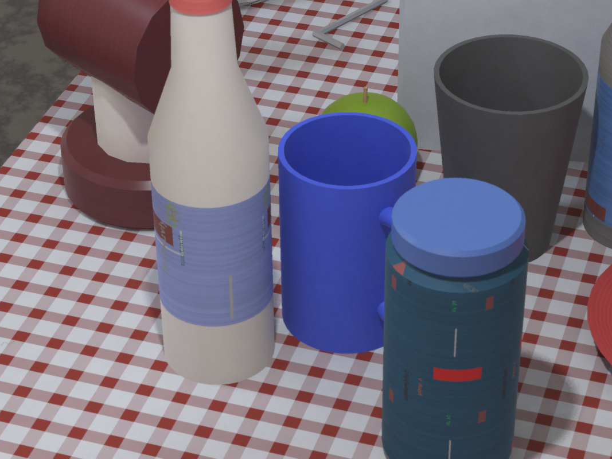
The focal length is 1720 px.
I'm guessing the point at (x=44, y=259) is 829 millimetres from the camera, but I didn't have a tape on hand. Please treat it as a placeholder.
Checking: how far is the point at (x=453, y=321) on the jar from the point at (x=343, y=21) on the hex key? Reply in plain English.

They're about 474 millimetres apart.

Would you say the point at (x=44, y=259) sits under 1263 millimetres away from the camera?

Yes

